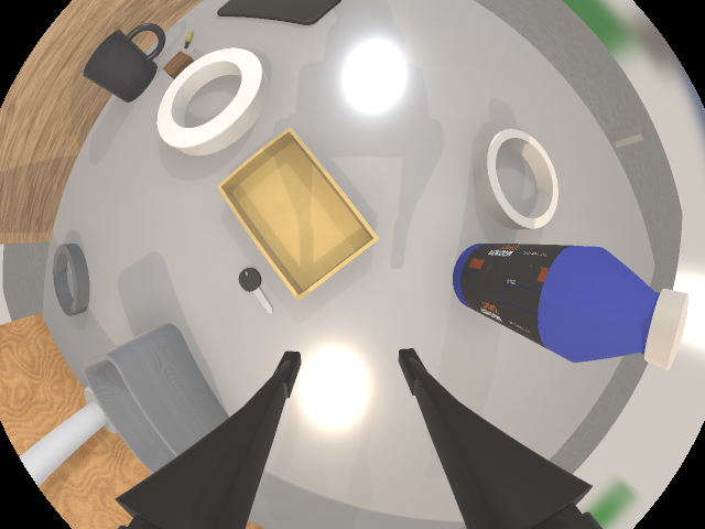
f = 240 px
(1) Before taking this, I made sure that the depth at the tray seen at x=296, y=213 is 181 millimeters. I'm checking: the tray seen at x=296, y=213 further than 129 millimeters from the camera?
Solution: yes
